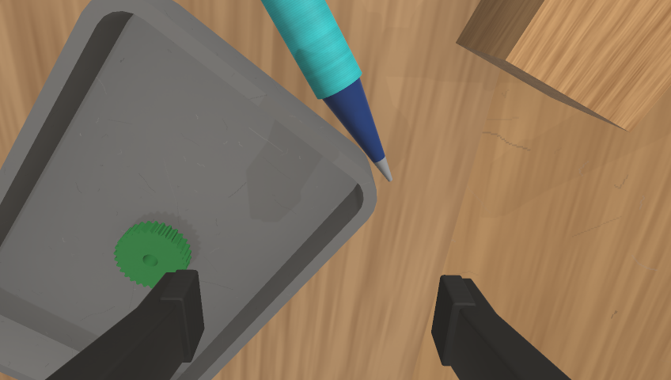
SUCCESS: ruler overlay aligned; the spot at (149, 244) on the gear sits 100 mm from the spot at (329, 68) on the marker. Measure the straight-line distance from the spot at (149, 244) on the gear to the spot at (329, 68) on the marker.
100 mm
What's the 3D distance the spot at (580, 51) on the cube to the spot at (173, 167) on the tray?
approx. 138 mm
